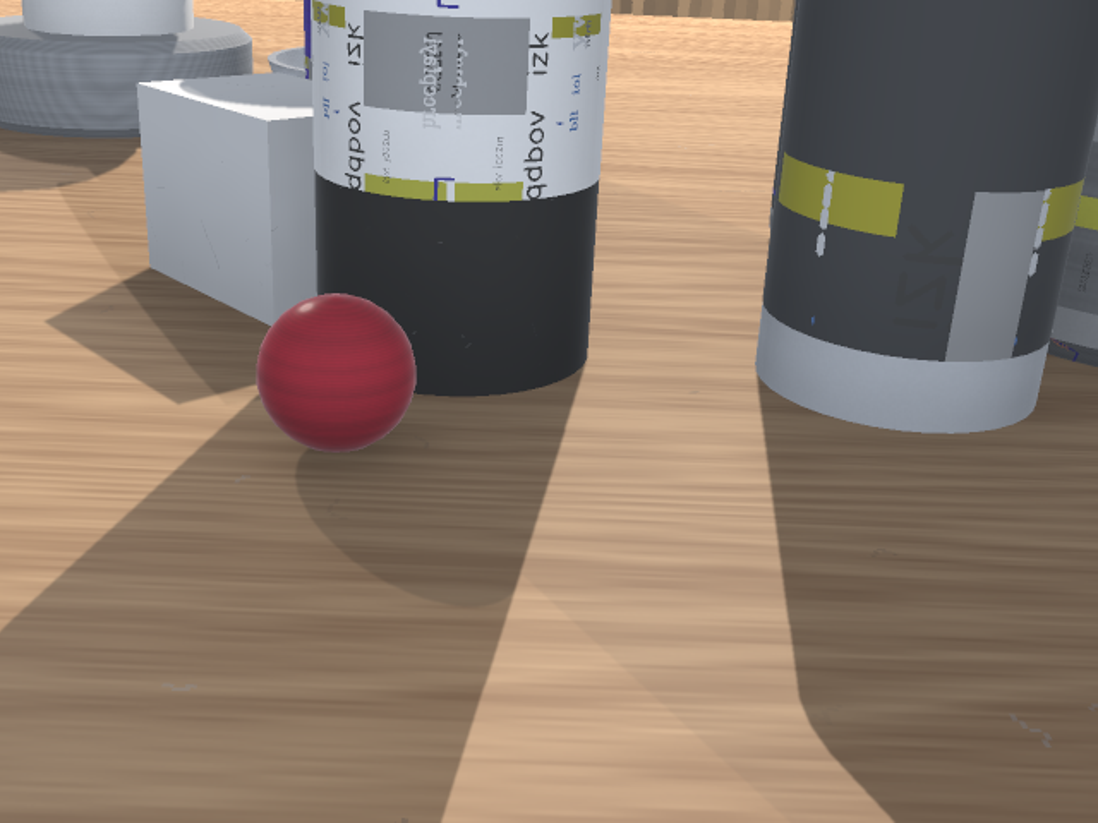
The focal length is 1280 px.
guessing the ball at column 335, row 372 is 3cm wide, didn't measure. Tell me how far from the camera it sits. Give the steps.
Real span ≈ 2.7 cm
Edges: (256, 372), (414, 372)
Span in pixels = 414 - 256 = 158 px
Depth = focal length * real span / span in pixels = 1280 * 2.7 / 158 = 21.9 cm
